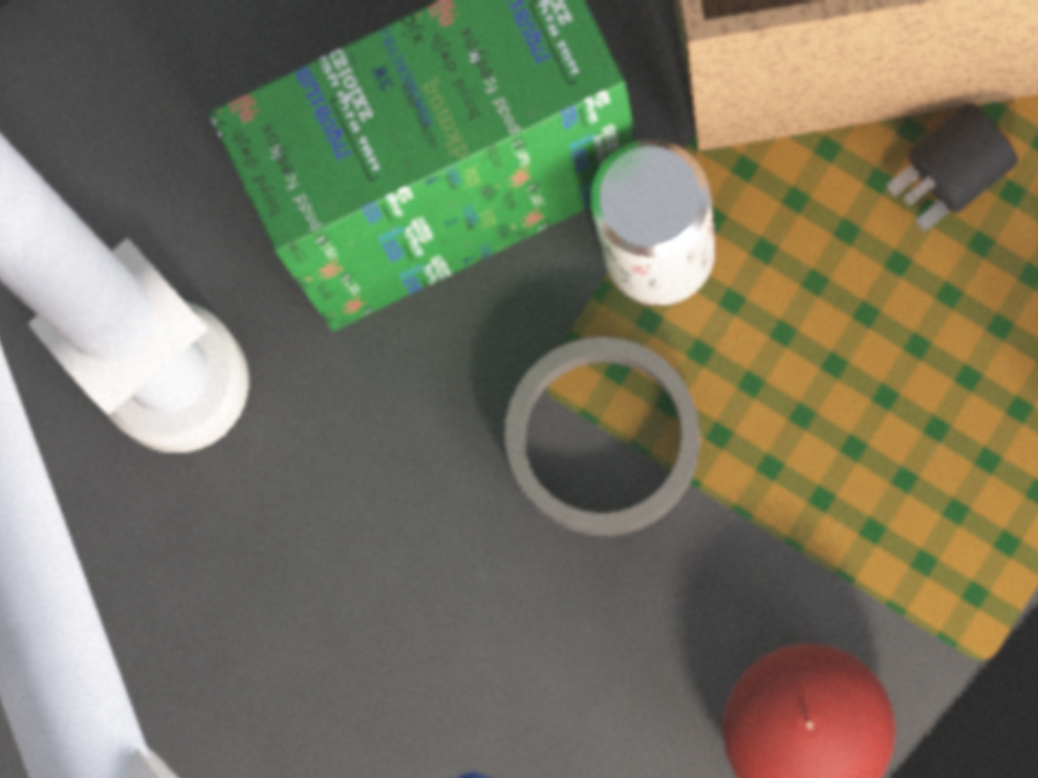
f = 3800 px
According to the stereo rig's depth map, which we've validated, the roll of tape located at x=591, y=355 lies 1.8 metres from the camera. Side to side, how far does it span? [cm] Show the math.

Depth = 180.0 cm (your figure)
Edges: (534, 366), (673, 505)
Apparent size = √((673 - 534)² + (505 - 366)²) = 197 px
Actual size = depth · apparent size / focal length = 180.0 · 197 / 3800 = 9.3 cm
